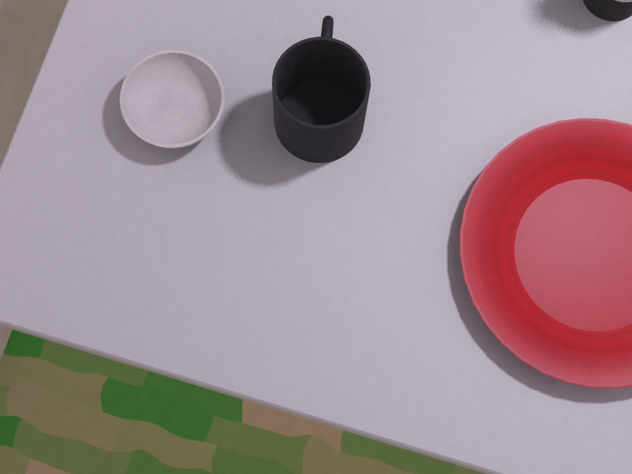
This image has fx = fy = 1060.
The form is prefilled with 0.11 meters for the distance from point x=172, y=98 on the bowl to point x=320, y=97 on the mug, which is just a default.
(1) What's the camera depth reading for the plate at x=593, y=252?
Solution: About 0.961 meters
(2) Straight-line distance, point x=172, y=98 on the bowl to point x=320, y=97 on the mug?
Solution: About 0.139 meters
